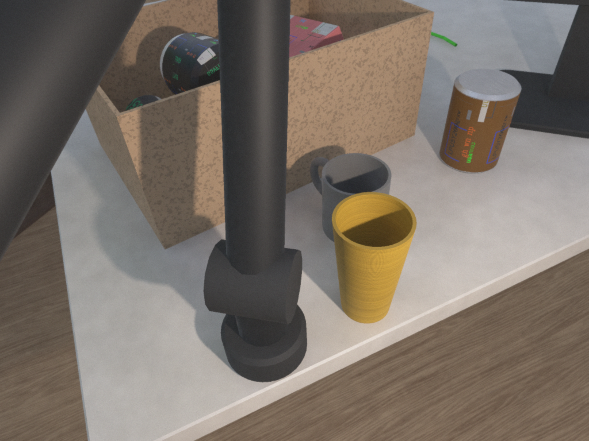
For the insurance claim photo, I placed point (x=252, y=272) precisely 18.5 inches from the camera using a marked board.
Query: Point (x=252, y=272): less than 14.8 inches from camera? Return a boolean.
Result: false
